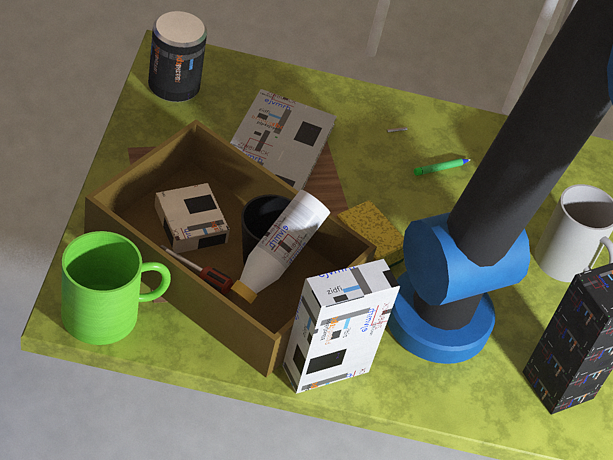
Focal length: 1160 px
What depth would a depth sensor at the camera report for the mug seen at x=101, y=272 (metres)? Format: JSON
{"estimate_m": 1.4}
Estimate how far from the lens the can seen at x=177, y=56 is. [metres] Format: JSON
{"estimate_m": 1.58}
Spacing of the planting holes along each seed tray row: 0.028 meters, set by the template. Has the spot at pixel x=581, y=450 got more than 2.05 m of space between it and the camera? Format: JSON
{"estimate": false}
